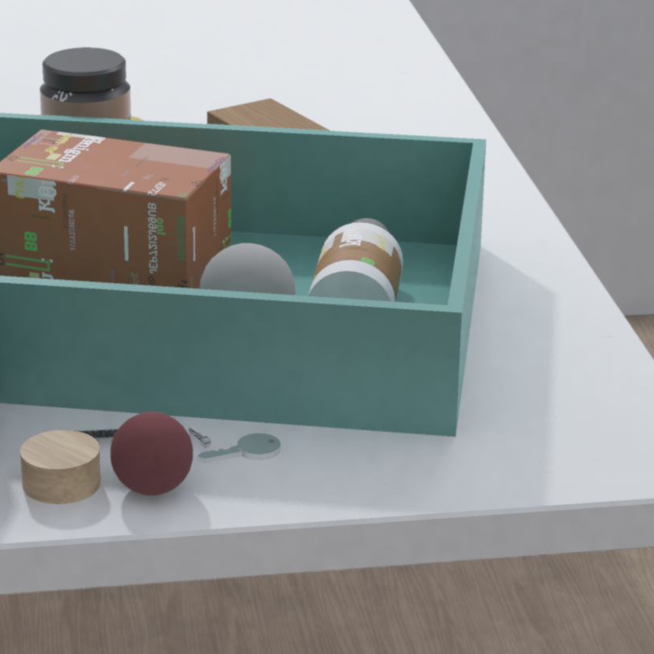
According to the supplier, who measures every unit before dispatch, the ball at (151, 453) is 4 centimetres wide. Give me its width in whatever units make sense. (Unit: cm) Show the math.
Physical size = 4.0 cm (from the question)
No estimate is needed, so the answer is 4.0 cm.
